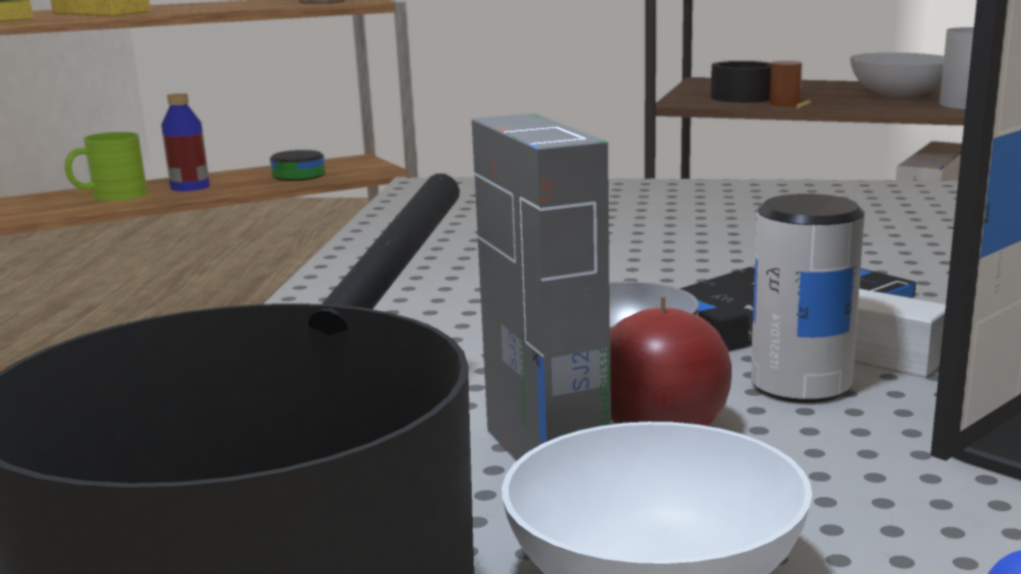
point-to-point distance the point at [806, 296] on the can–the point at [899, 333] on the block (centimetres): 10.3
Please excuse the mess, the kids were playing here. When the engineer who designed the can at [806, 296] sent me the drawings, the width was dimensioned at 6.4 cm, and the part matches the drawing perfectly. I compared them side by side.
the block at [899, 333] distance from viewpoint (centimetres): 81.1
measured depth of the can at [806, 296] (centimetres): 74.1
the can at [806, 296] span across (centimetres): 6.4
